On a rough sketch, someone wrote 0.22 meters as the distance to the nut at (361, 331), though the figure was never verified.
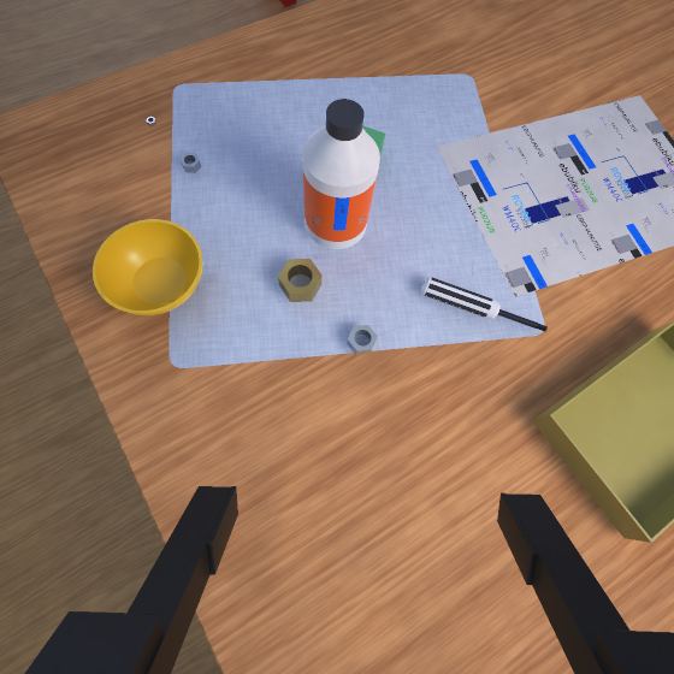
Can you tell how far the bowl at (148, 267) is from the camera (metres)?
About 0.441 meters

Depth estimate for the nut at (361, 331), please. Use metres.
About 0.426 meters

